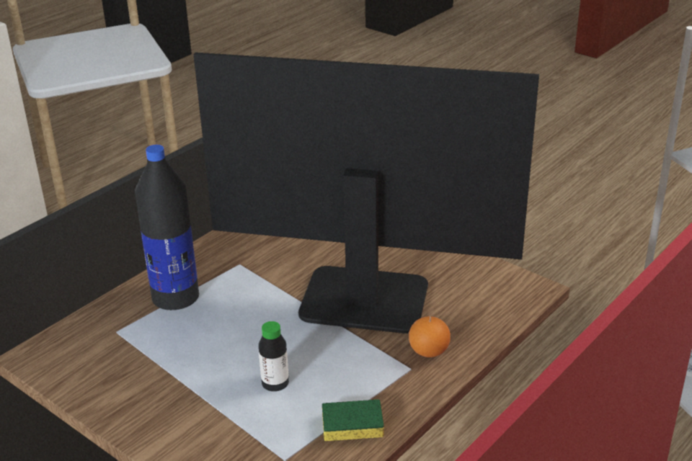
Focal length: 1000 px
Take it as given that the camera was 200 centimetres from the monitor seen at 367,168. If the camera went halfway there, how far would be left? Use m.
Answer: 1
